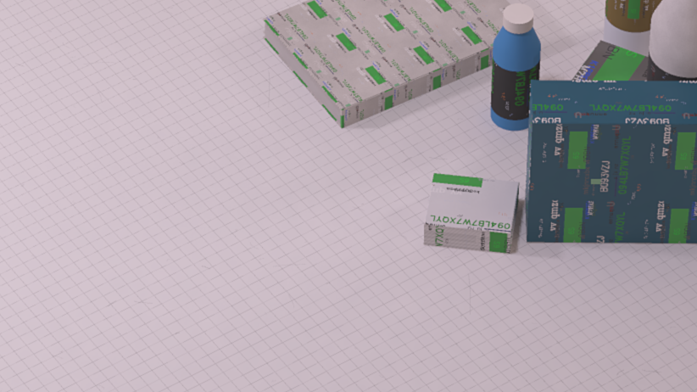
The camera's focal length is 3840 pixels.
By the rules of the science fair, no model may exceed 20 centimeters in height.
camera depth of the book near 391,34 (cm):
391
